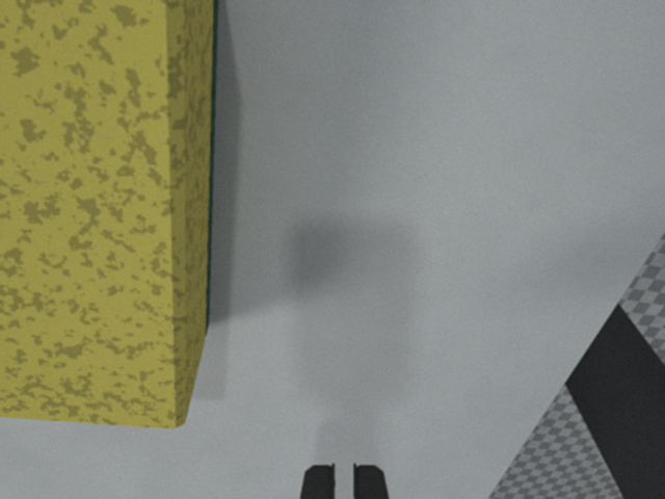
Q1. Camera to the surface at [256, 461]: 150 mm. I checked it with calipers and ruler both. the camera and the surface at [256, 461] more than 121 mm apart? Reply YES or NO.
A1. YES

